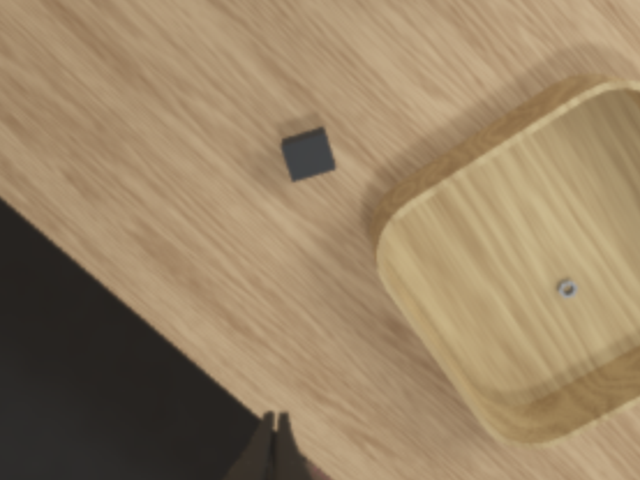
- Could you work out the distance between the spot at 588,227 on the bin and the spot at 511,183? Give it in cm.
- About 6.9 cm.
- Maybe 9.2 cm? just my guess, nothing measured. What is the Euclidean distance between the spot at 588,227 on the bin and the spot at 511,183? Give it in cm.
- About 6.9 cm.
